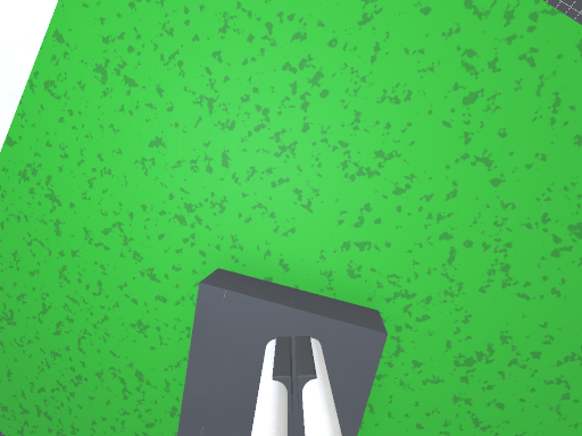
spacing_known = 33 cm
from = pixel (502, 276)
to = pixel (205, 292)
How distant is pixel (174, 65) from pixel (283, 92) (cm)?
It comes to 14 cm.

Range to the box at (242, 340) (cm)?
The depth is 26.8 cm.

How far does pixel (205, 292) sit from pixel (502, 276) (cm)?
I'll go with the given 33 cm.

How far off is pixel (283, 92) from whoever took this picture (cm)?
27.3 cm from the camera.

